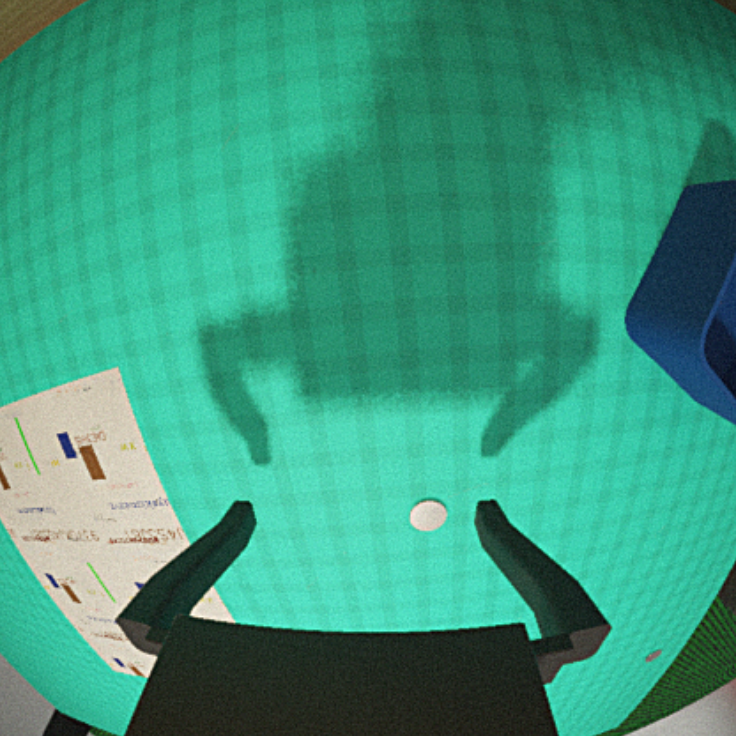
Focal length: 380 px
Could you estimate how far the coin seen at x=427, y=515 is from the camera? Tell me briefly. Seen from the camera, the coin seen at x=427, y=515 lies at a depth of 18.3cm.
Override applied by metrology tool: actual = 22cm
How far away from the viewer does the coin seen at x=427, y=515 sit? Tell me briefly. Along the camera's viewing axis, the coin seen at x=427, y=515 is 22cm out.
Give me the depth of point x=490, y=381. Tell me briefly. The camera sees point x=490, y=381 at a depth of 20cm.
